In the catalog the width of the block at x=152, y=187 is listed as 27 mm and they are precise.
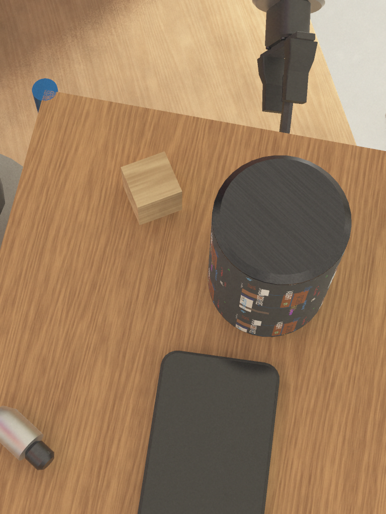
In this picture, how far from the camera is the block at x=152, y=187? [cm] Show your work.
Actual span = 2.7 cm (given)
Endpoints: (127, 197), (176, 178)
Apparent span = √((176 - 127)² + (197 - 178)²) = 53 px
Focal length ≈ 1030 px
Depth = focal length × actual span / apparent span = 1030 × 2.7 / 53 = 52.5 cm
